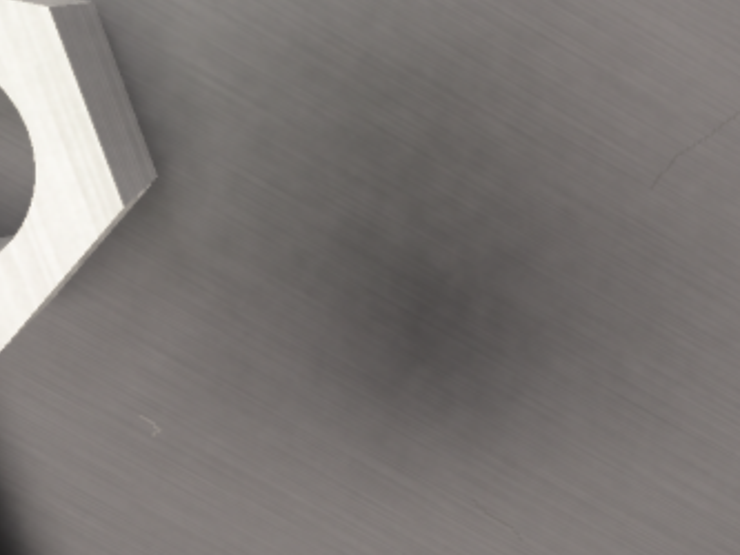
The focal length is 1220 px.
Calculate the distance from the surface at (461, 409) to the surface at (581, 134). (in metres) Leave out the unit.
0.038
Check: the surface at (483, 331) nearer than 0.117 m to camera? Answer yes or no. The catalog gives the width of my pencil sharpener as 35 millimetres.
no
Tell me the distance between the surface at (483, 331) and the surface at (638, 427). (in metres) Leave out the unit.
0.023
